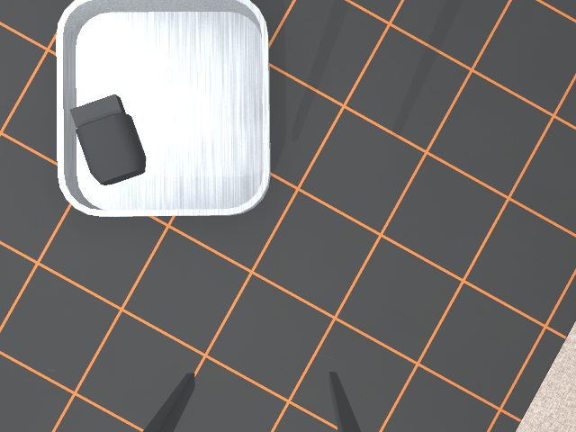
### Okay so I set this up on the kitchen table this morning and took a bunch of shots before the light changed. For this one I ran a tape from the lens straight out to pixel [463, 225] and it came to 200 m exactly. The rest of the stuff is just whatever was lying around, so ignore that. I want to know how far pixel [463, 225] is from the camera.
Roughly 199 mm. The 200 m figure must have the wrong number or unit.

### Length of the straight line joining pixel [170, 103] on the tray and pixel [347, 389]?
Looks like 160 mm.

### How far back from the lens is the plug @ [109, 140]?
Depth: 179 mm.

